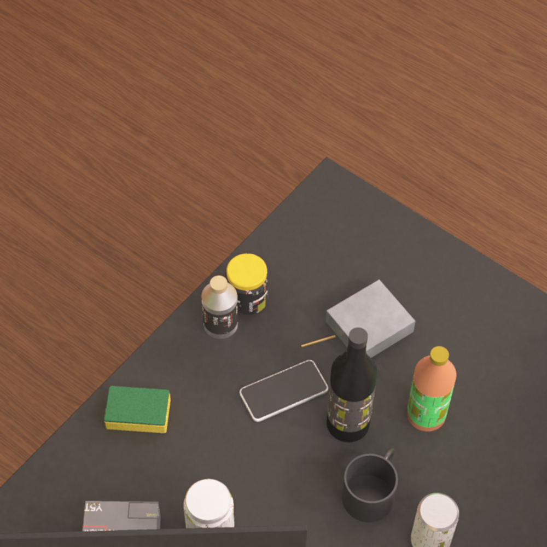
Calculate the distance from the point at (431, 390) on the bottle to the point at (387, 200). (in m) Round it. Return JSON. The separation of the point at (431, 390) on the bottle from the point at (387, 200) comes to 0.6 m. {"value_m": 0.6}
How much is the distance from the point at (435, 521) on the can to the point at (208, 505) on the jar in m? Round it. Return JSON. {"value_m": 0.4}
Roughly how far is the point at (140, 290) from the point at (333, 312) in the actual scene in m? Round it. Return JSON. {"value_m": 1.4}
